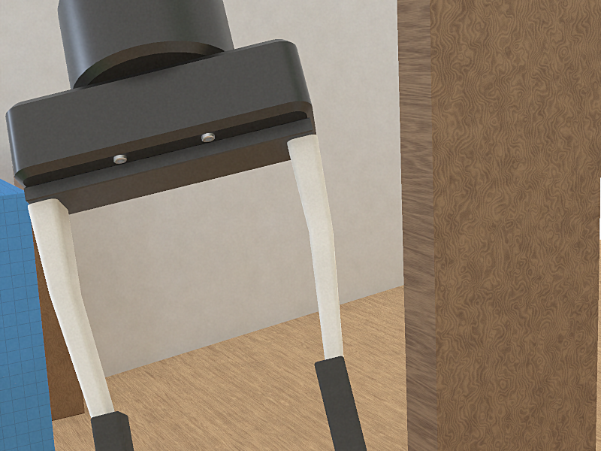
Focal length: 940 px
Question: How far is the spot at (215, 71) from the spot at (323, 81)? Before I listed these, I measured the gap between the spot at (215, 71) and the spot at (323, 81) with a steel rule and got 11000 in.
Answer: 11000 in can't be right. It looks like about 151.4 in.

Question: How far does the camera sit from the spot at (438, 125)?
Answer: 80.1 in

